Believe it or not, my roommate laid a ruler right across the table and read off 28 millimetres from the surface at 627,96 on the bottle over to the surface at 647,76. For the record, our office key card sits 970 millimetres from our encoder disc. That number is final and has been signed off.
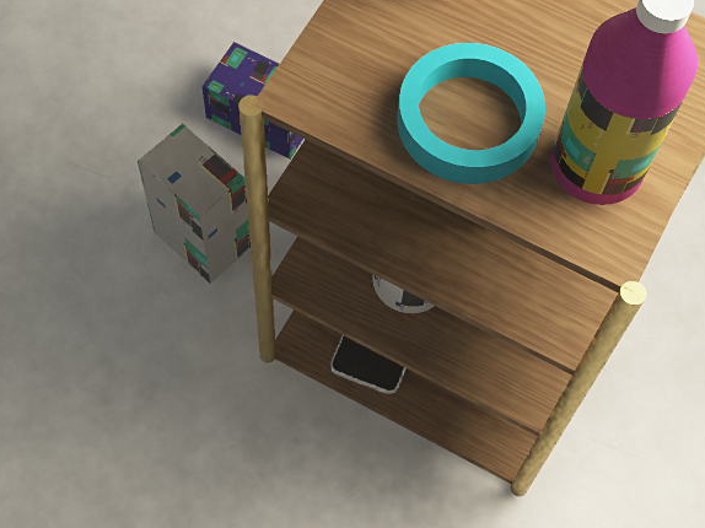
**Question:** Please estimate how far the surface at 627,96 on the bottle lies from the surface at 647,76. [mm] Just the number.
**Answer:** 28

